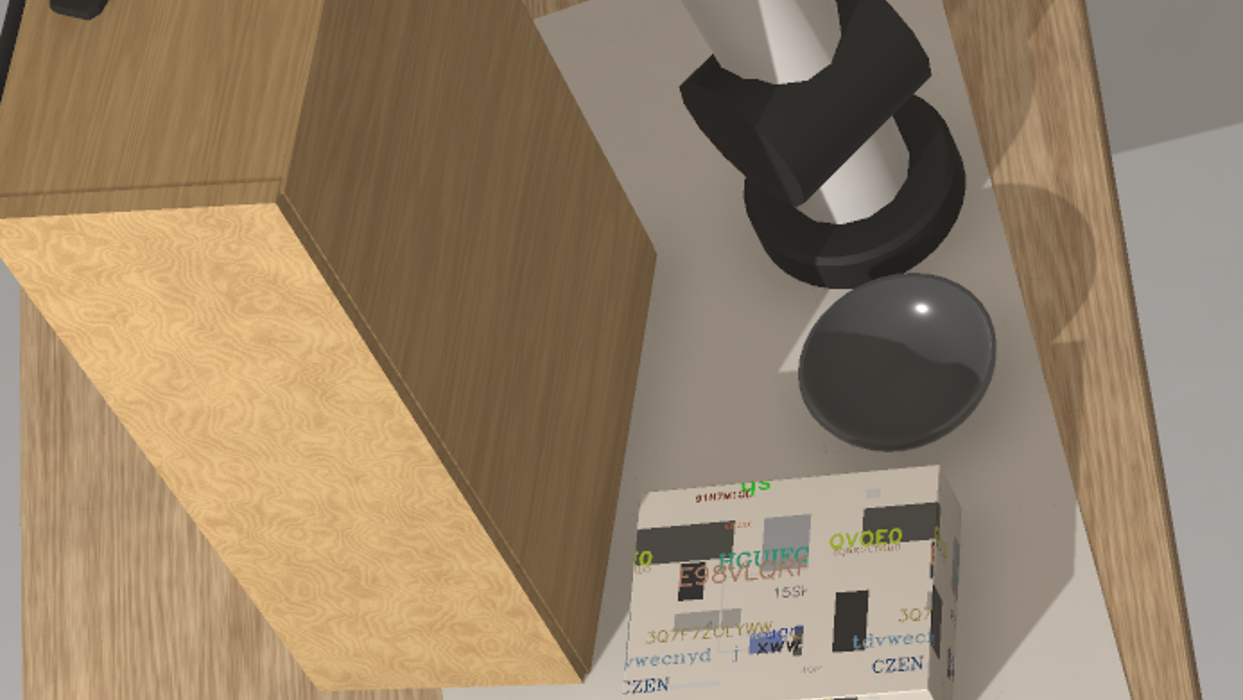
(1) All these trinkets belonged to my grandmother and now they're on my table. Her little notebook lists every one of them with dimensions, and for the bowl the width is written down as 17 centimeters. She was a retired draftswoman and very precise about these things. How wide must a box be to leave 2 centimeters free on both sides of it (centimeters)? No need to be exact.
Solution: 21 centimeters
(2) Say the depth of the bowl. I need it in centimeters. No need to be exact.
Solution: 421 centimeters
